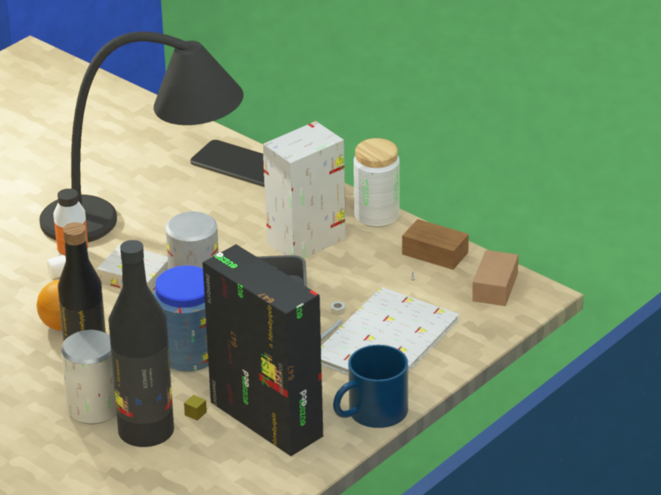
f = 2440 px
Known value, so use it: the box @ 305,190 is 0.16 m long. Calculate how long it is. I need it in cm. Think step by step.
Physical span = 16.0 cm (your figure)
Answer: 16.0 cm
